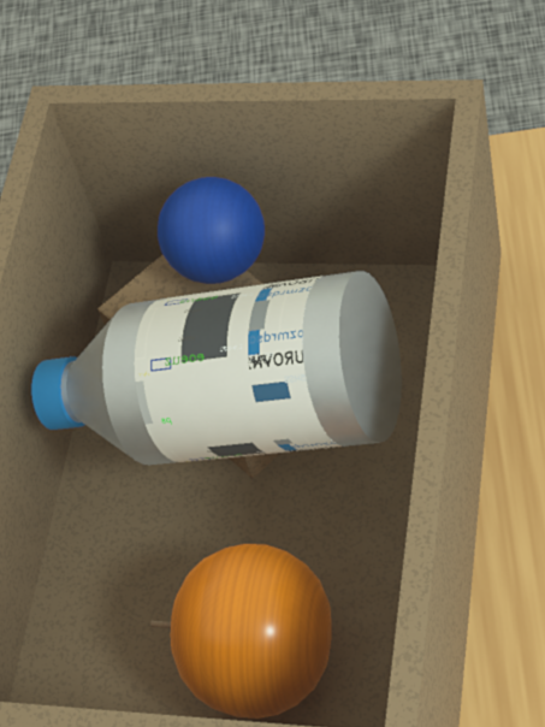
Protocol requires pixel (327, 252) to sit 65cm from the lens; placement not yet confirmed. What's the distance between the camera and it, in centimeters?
About 85.1 centimeters

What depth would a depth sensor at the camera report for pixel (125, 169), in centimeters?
About 81.9 centimeters

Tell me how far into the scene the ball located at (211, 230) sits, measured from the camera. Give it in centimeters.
About 76.6 centimeters

